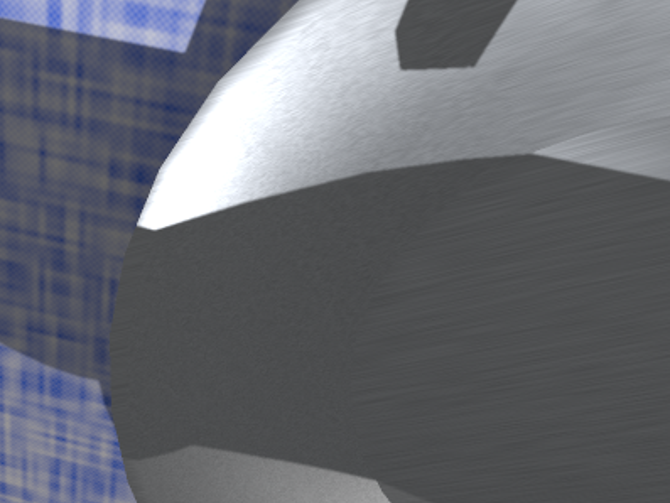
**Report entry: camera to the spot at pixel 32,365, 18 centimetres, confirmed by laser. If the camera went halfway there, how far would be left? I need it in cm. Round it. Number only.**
9

